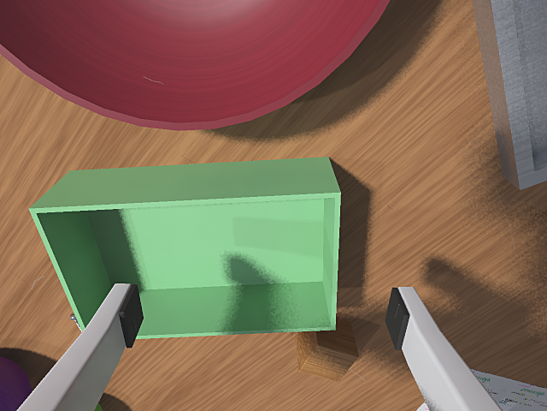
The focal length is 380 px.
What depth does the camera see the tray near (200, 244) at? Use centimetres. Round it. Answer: 22
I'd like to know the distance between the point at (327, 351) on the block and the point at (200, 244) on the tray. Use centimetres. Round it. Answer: 10
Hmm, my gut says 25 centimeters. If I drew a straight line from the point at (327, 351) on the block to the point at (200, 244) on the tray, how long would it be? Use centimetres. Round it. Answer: 10
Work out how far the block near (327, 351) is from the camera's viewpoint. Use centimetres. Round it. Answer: 23
